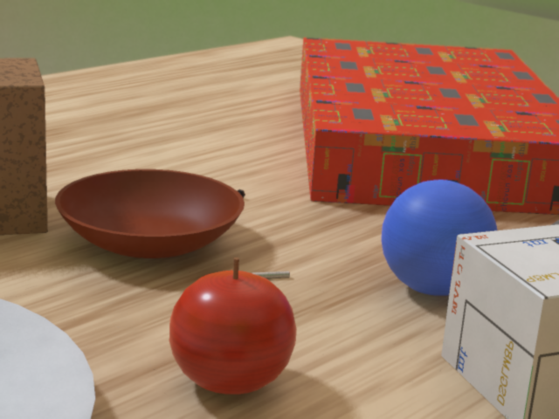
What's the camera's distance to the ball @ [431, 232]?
0.576 m.
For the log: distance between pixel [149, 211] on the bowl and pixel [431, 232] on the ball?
0.205 m.
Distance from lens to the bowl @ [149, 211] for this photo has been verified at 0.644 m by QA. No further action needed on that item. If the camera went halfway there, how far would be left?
0.322 m.
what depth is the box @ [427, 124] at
0.703 m.
